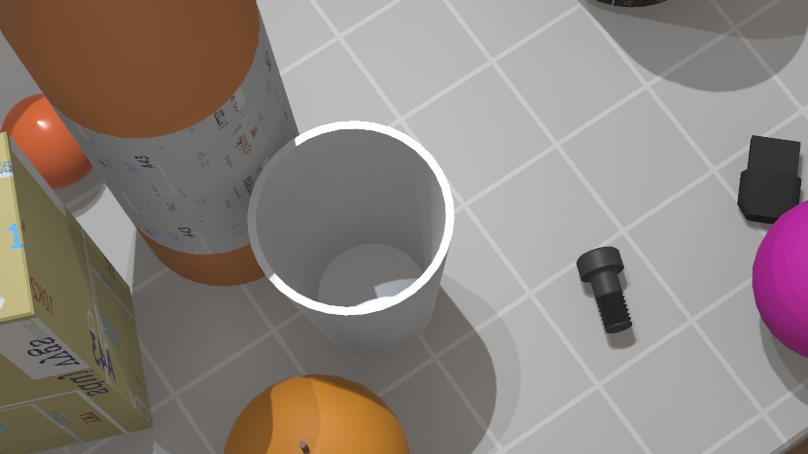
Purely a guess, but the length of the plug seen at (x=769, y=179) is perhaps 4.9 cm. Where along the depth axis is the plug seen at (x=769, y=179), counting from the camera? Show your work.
Actual size ≈ 3.8 cm
Opposite edges: (764, 223), (776, 139)
Apparent size = sqrt((776 - 764)^2 + (223 - 139)^2) = 85 px
Focal length ≈ 1440 px
Depth = focal length * actual size / apparent size = 1440 * 3.8 / 85 = 64.4 cm
